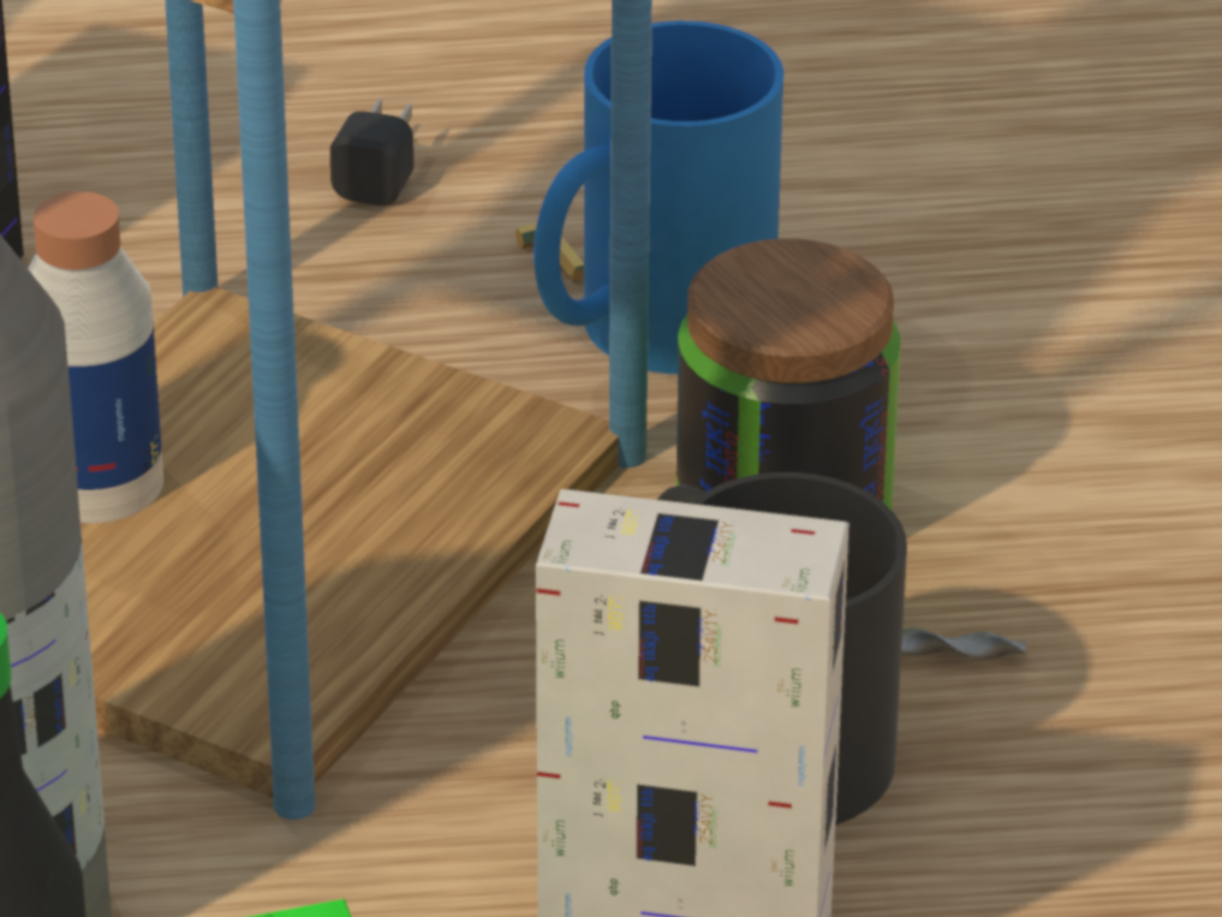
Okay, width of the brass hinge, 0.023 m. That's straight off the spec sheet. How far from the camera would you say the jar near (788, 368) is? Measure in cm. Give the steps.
True size ≈ 7.7 cm
Edges: (678, 365), (898, 376)
Size in the image = sqrt((898 - 678)^2 + (376 - 365)^2) = 220 px
Focal length ≈ 4640 px
Depth = focal length * true size / size in the image = 4640 * 7.7 / 220 = 162.4 cm
